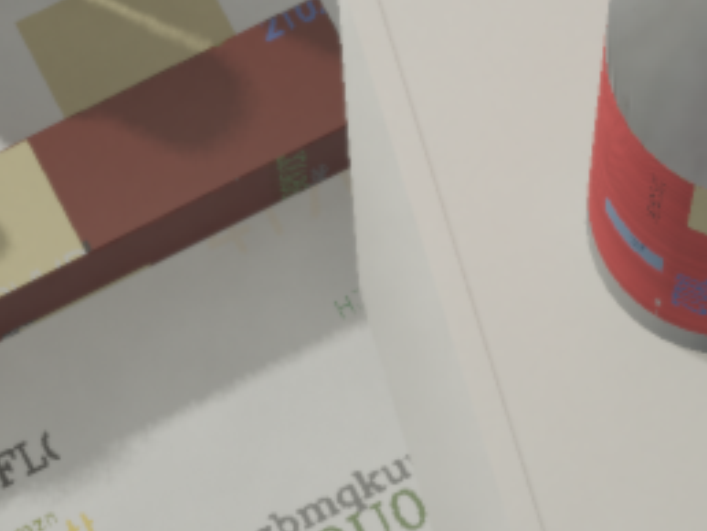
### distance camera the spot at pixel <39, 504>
about 1205 millimeters

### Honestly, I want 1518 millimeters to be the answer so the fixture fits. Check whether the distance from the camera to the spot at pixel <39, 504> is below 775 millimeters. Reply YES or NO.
NO

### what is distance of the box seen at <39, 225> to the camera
about 1187 millimeters

